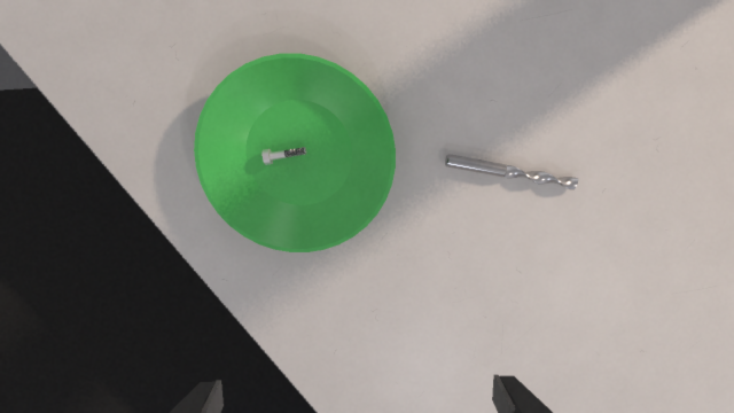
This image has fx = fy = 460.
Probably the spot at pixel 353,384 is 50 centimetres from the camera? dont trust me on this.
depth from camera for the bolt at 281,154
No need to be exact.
34 centimetres
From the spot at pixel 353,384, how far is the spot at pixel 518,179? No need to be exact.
23 centimetres
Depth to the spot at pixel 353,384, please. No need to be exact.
41 centimetres
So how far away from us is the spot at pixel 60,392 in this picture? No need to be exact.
50 centimetres
